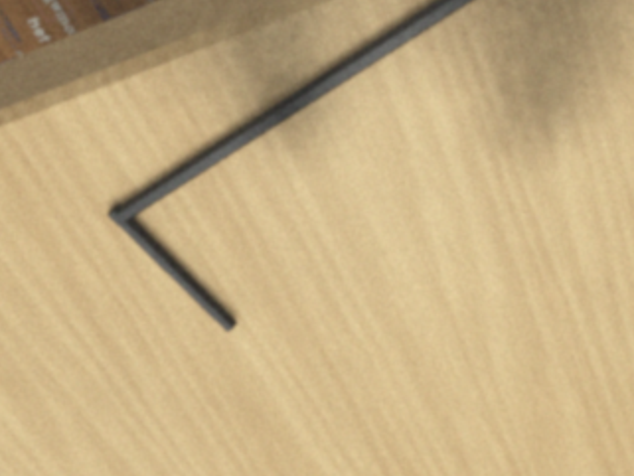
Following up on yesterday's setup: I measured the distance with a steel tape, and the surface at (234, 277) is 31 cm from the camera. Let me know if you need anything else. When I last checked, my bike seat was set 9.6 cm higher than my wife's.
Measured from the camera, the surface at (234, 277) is 31 cm away.
